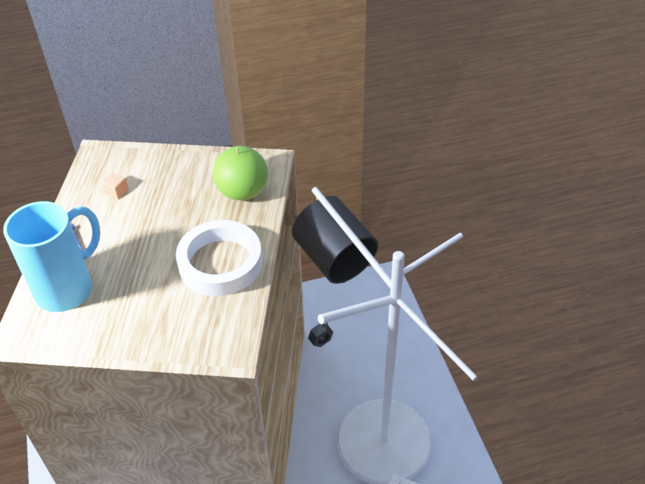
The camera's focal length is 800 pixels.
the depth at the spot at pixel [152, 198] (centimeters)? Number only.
105.4

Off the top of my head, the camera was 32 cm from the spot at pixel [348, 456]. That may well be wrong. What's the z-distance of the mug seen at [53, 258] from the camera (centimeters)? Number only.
86.8

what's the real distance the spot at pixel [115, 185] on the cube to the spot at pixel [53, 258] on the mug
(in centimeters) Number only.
19.5

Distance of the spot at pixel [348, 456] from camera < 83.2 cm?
no

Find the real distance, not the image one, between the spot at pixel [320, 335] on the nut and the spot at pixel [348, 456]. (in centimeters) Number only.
37.6

